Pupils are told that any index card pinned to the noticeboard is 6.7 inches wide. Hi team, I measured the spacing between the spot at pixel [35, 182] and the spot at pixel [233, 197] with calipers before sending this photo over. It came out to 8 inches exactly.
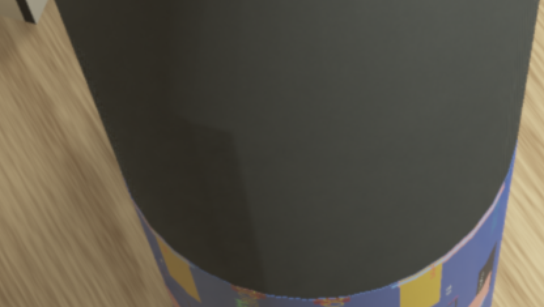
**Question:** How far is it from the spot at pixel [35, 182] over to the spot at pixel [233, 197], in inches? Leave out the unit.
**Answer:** 8

